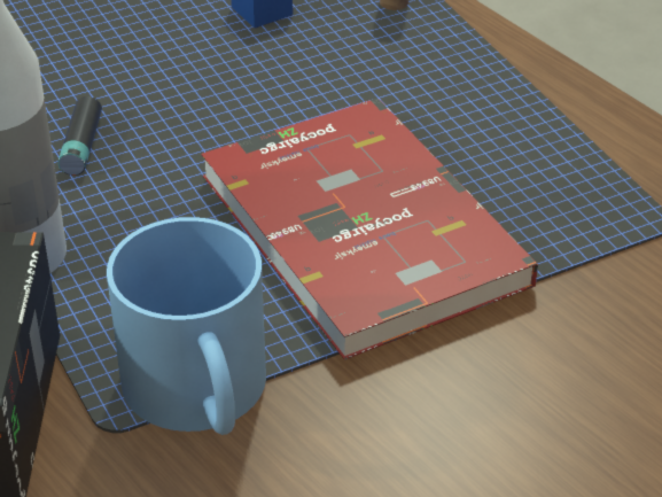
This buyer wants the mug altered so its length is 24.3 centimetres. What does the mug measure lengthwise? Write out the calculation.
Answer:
Depth ≈ 86.2 cm
Edge pixels: (182, 218), (190, 430)
Apparent size = √((190 − 182)² + (430 − 218)²) = 212 px
Focal length ≈ 1560 px
True size = depth × apparent size / focal length = 86.2 × 212 / 1560 = 11.7 cm
